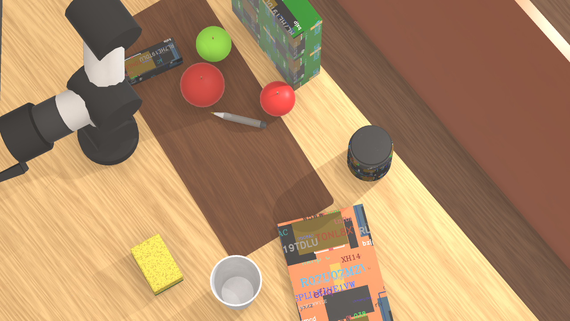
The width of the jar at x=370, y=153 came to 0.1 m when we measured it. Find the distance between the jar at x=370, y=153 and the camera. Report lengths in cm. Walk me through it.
True size = 10.0 cm (as stated)
Opposite edges: (348, 149), (392, 156)
Apparent size = √((392 − 348)² + (156 − 149)²) = 45 px
Focal length ≈ 1990 px
Distance from the camera = focal length × true size ÷ apparent size = 1990 × 10.0 ÷ 45 = 442.2 cm
